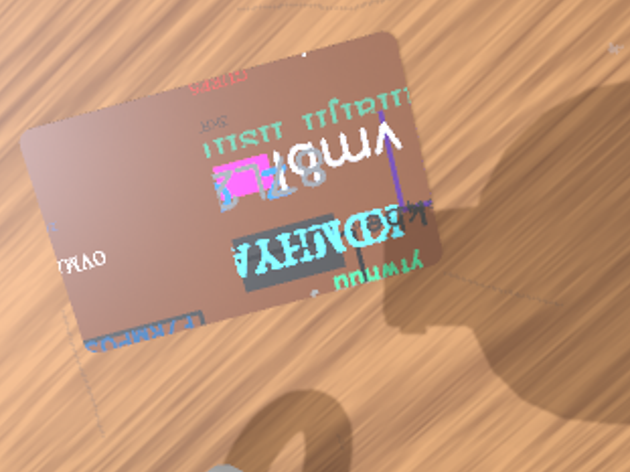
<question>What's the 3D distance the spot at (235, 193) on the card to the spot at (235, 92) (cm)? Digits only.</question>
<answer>2.2</answer>
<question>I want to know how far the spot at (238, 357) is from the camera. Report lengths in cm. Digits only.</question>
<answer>23.9</answer>
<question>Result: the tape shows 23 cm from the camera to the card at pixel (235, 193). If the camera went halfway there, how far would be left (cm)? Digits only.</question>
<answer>11.5</answer>
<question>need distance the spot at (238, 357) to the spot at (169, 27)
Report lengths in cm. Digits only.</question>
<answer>7.7</answer>
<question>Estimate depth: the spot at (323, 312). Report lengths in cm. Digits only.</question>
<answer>23.9</answer>
